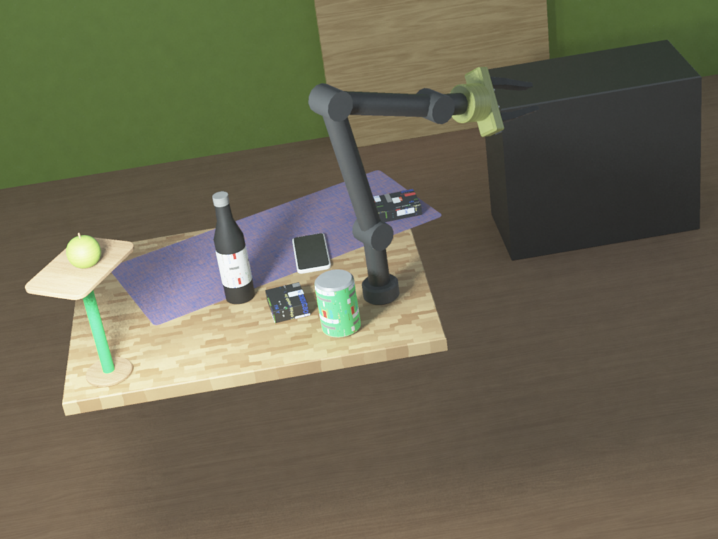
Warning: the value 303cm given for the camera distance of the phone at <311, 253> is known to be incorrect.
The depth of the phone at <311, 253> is 273cm.
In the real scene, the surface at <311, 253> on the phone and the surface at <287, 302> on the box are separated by 22cm, point to point.
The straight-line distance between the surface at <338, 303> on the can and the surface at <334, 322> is 4cm.
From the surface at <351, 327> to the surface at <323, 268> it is 26cm.
